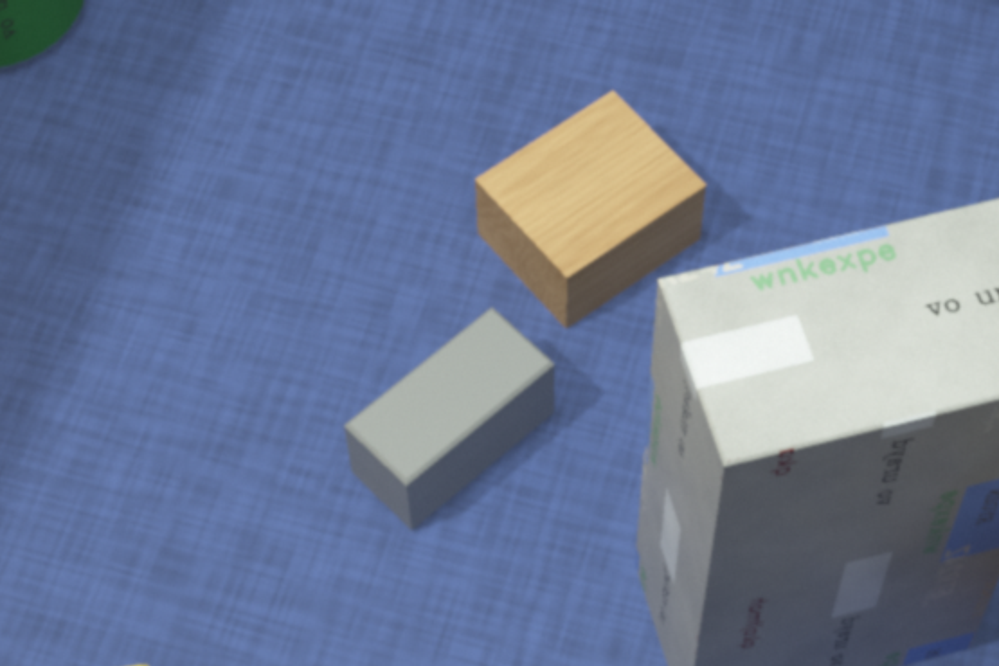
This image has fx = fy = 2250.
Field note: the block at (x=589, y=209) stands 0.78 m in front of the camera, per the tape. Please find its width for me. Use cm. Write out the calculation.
Distance from the camera ≈ 78.0 cm (as stated)
Edges: (507, 263), (672, 151)
Size in the image = √((672 - 507)² + (263 - 151)²) = 199 px
True size = distance from the camera · size in the image / focal length = 78.0 · 199 / 2250 = 6.9 cm
